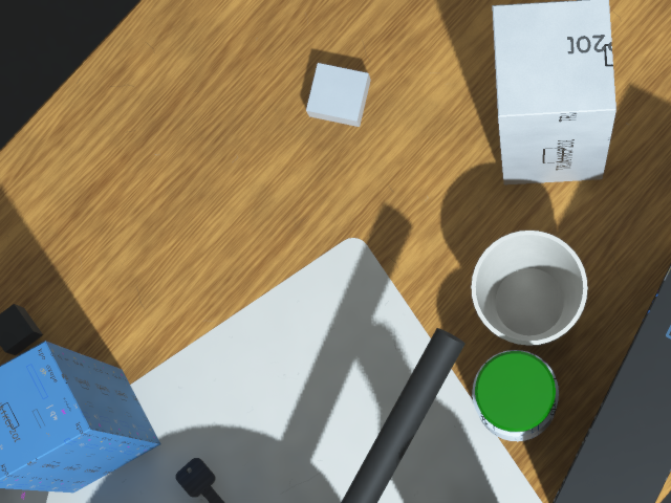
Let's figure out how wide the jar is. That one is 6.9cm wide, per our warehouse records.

6.9cm

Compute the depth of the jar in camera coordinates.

138.1cm

